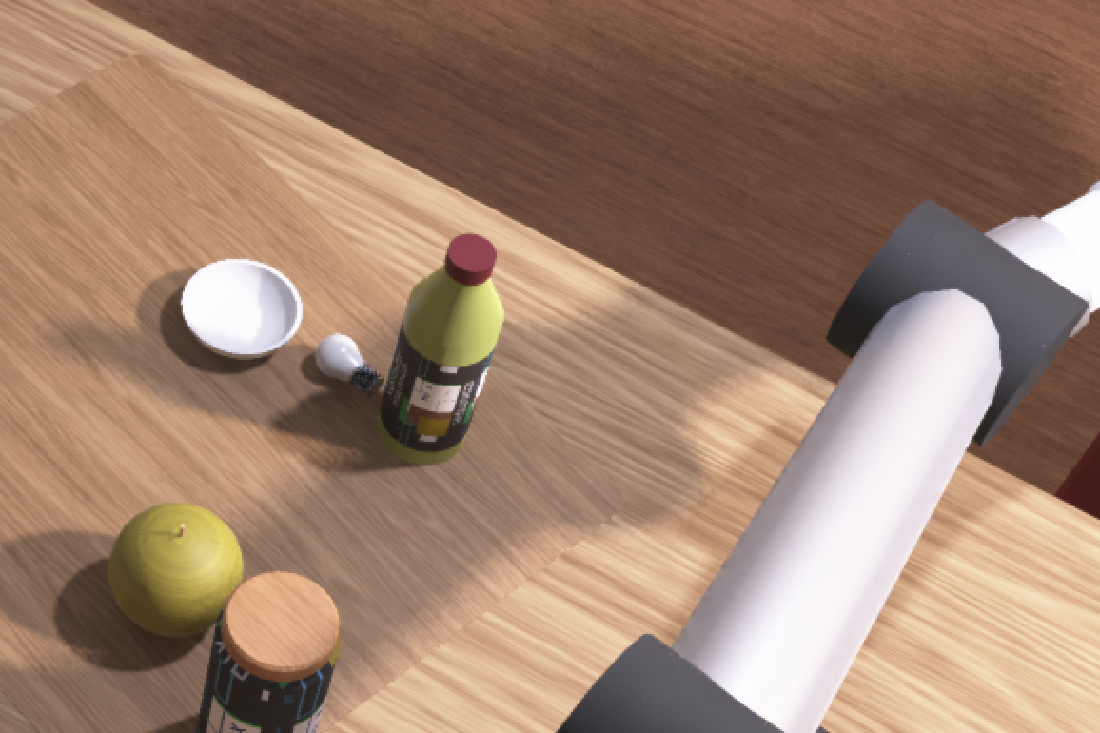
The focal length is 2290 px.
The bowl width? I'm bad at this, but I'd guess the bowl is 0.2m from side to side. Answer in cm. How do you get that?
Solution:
Depth ≈ 156.3 cm
Opposite edges: (183, 309), (301, 309)
Apparent span = 301 - 183 = 118 px
Actual span = depth · apparent span / focal length = 156.3 · 118 / 2290 = 8.1 cm
